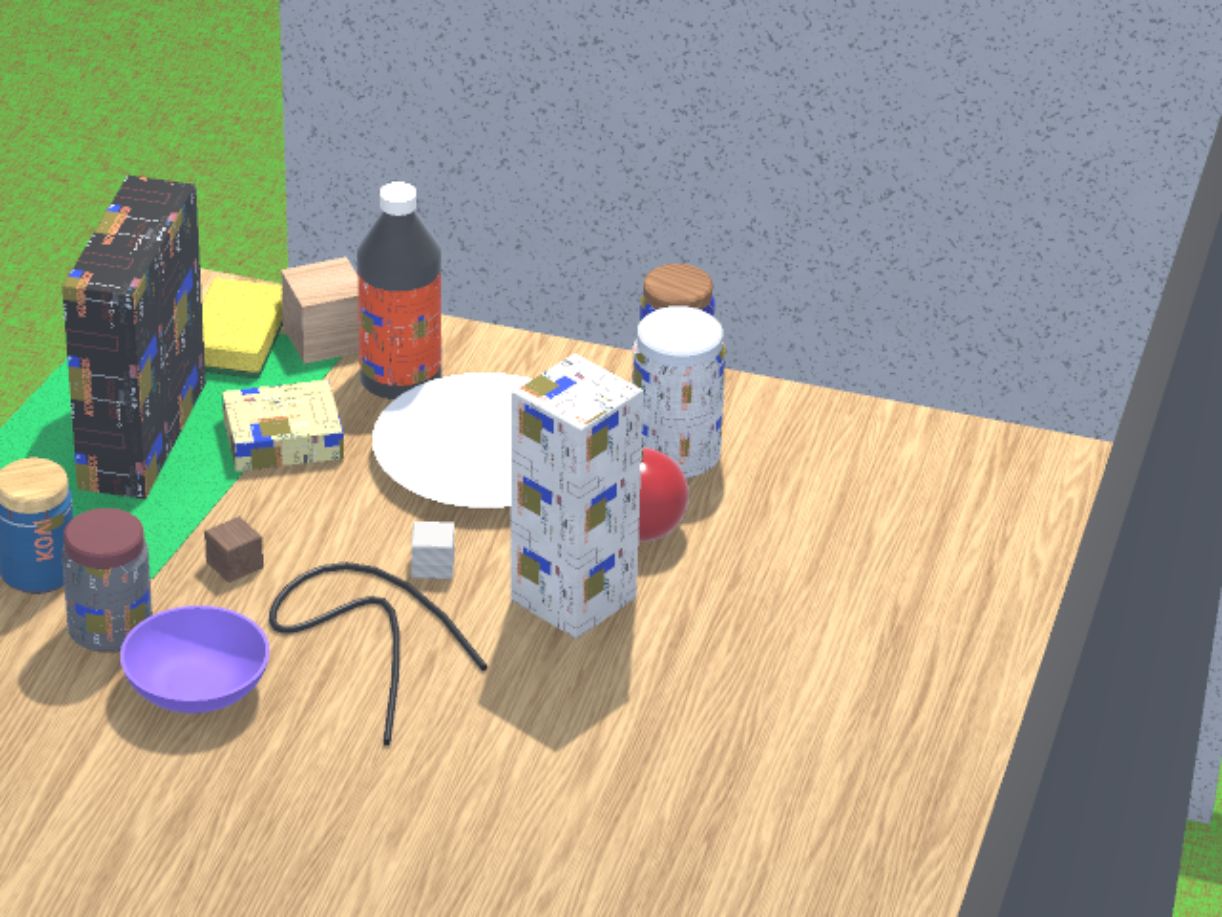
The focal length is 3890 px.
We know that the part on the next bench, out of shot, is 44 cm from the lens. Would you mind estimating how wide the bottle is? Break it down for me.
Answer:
Depth ≈ 322.4 cm
Endpoints: (358, 290), (440, 290)
Size in pixels = 440 − 358 = 82 px
True size = depth × size in pixels ÷ focal length = 322.4 × 82 ÷ 3890 = 6.8 cm
